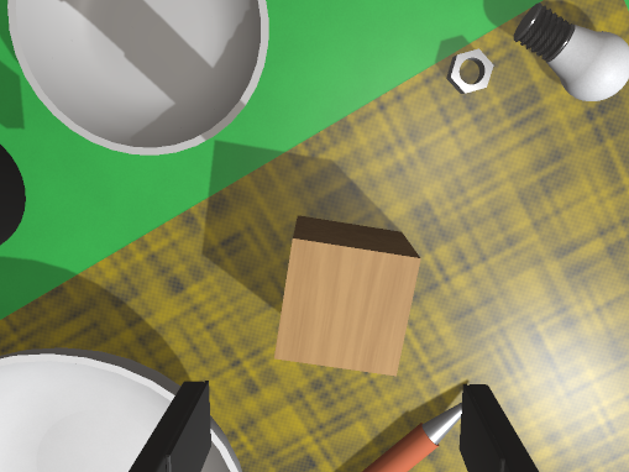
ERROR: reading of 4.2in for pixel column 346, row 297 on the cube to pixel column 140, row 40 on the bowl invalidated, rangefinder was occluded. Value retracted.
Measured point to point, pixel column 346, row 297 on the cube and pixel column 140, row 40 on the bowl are 5.4in apart.
